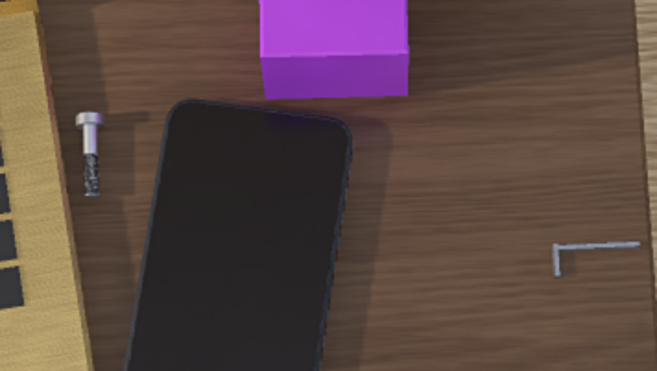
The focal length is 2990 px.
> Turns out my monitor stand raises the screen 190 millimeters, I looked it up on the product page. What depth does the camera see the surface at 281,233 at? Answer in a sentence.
The camera is 1164 millimeters from the surface at 281,233.
